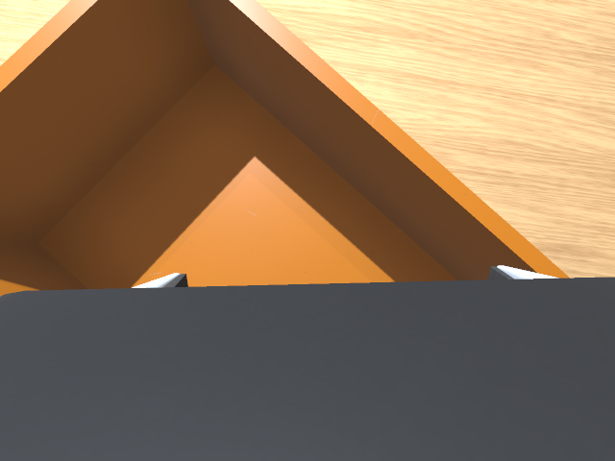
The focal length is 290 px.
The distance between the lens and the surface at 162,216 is 0.185 m.
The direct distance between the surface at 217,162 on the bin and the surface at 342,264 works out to 0.104 m.
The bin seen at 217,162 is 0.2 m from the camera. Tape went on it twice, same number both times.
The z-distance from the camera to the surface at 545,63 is 0.218 m.
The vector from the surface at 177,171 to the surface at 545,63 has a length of 0.279 m.
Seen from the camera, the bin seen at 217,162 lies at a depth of 0.2 m.
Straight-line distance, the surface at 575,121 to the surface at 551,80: 0.035 m.
